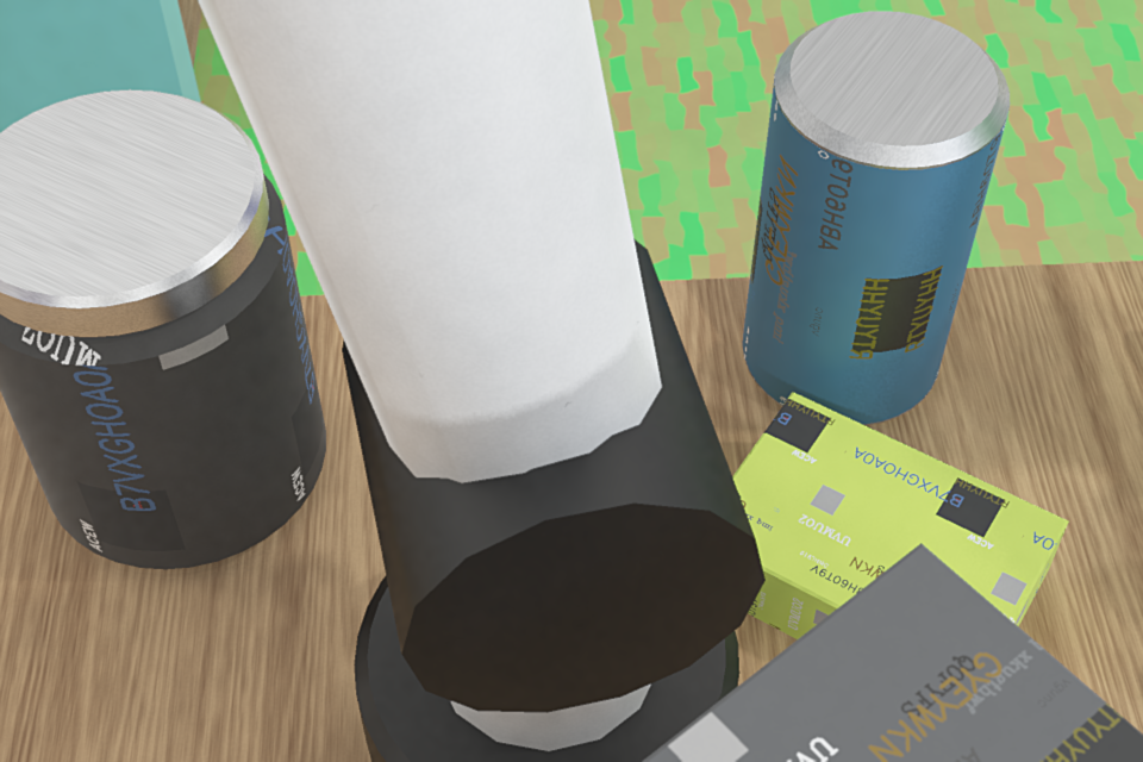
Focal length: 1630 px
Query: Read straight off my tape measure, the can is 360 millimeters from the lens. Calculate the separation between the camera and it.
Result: 360 millimeters
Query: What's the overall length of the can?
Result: About 99 millimeters
